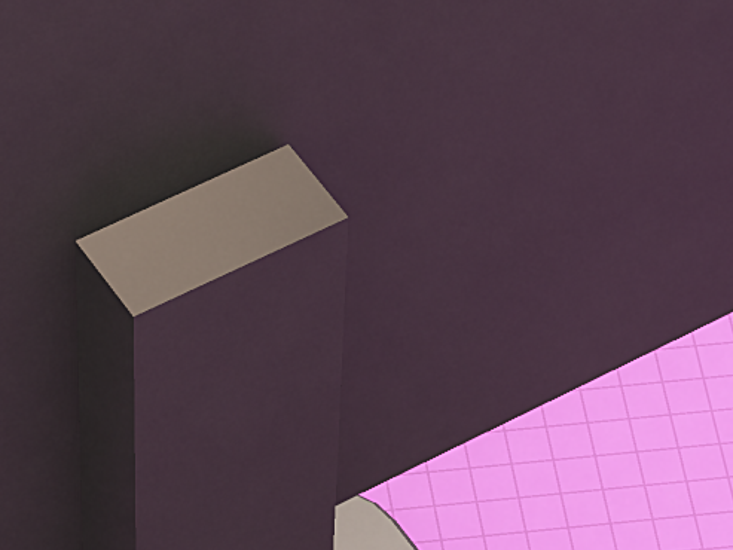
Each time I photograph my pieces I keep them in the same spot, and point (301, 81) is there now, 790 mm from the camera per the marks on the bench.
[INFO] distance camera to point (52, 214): 776 mm
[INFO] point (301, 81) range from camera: 790 mm
